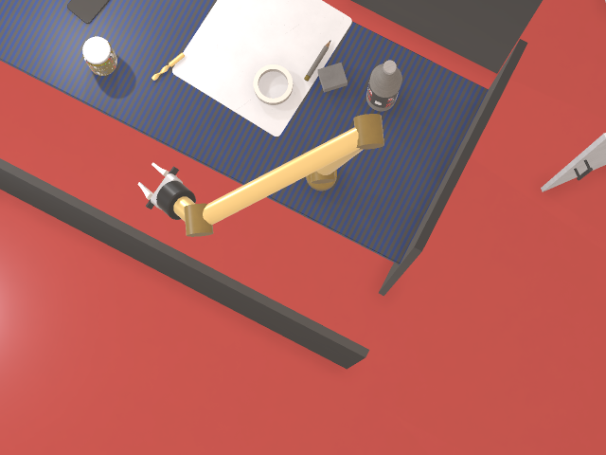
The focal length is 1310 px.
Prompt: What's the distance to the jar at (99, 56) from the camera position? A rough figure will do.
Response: 321 cm

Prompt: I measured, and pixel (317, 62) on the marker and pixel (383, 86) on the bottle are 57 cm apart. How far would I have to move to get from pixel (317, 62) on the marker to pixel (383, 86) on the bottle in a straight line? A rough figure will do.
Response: 57 cm

